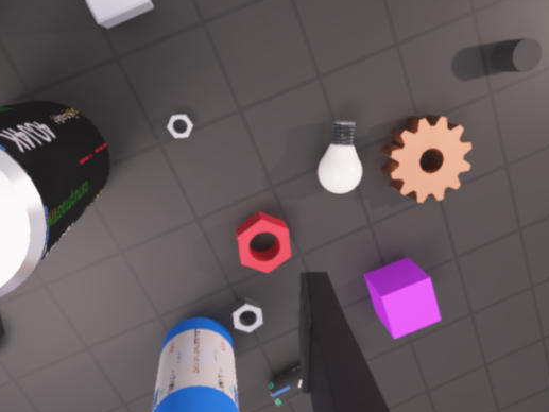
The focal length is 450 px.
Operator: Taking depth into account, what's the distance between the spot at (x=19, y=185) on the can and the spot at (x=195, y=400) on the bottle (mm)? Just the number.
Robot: 140
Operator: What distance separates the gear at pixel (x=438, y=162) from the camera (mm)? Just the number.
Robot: 291
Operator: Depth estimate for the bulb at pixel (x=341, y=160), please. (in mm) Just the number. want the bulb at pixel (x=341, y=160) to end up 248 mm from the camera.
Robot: 270
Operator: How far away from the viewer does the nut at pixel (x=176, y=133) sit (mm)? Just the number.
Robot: 269
